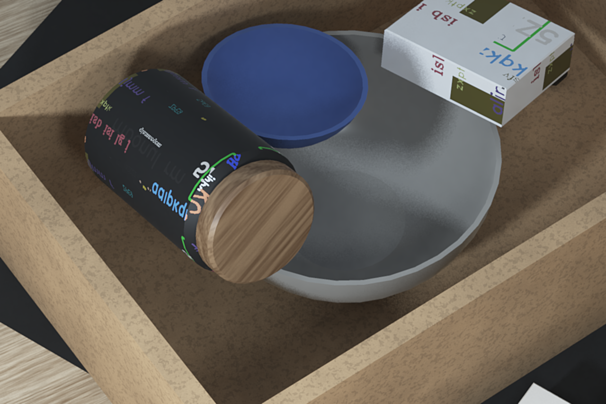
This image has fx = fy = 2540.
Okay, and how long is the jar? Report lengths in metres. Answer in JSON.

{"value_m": 0.14}

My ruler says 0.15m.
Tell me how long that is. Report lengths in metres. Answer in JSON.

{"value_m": 0.15}

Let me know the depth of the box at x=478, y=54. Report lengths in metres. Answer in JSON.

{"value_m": 1.54}

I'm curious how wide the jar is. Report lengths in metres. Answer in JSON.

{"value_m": 0.08}

